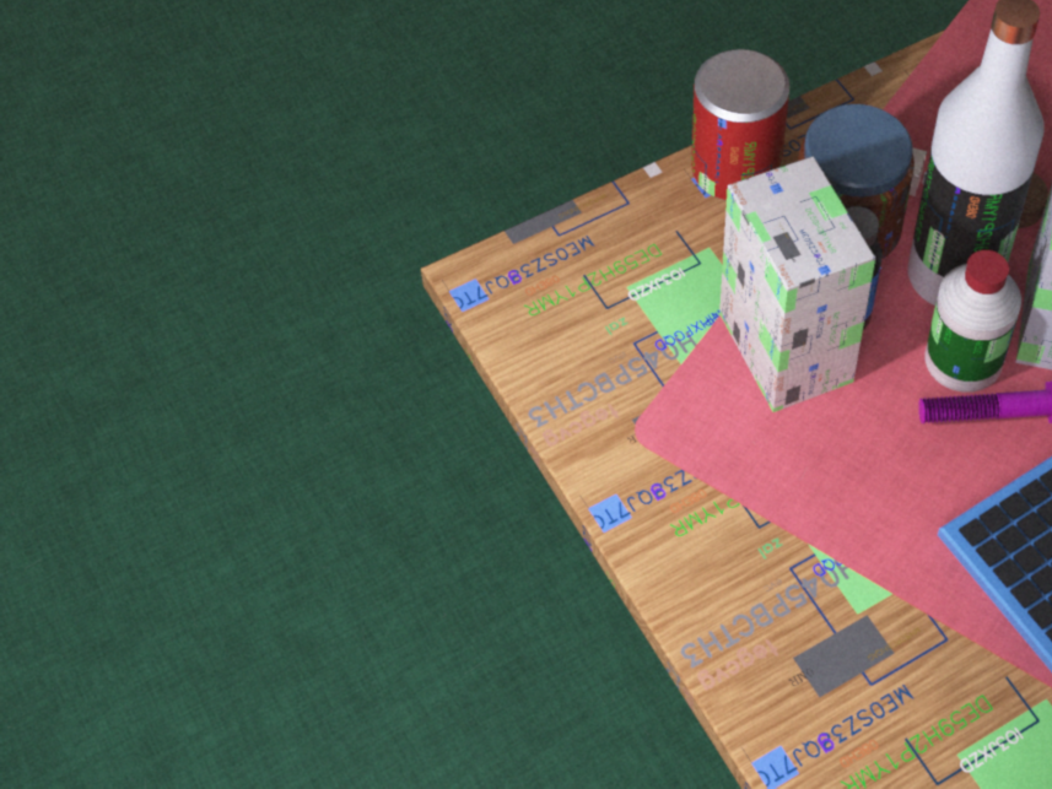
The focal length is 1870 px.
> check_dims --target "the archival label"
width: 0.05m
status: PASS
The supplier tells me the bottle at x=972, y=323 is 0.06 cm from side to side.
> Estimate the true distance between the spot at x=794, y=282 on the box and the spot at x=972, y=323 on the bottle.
Approximately 0.16m.
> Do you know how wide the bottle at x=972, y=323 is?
Roughly 0.06m. The 0.06 cm figure must have the wrong number or unit.
